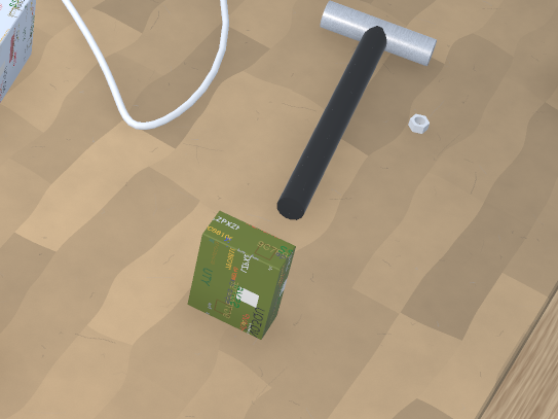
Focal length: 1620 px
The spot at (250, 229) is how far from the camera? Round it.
Around 125 centimeters.
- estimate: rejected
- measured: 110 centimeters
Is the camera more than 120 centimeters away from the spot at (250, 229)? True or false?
False.
